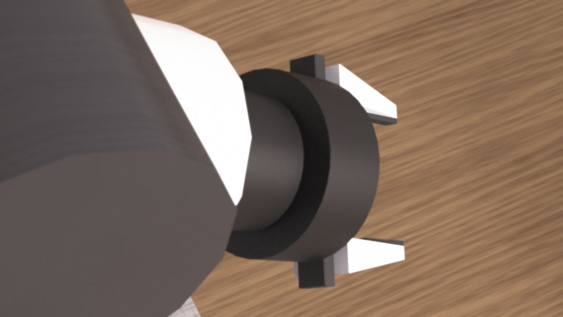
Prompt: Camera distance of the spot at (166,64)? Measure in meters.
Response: 0.372m.

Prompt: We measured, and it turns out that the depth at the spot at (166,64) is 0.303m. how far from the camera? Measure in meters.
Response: 0.303m.

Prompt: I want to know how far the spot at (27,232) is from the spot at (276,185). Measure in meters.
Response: 0.107m.

